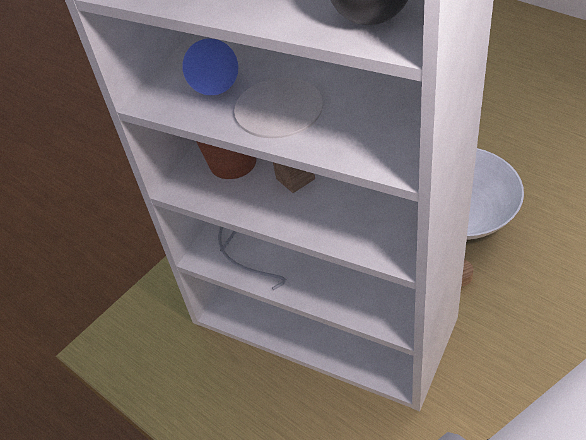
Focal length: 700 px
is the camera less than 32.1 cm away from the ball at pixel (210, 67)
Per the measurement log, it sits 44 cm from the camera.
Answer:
no
